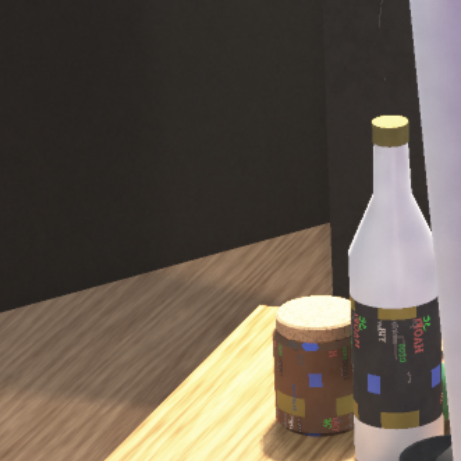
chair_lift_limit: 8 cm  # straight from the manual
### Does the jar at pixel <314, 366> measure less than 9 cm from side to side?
yes

